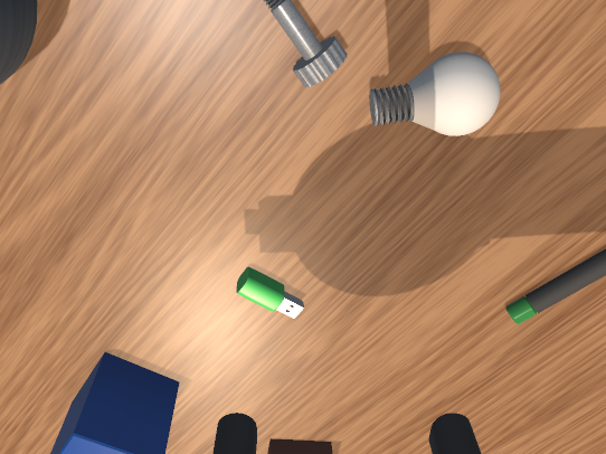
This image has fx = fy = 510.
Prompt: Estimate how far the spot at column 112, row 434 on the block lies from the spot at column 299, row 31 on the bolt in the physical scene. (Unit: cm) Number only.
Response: 18.8

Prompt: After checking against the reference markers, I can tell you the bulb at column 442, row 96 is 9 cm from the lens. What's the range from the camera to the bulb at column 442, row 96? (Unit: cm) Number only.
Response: 9

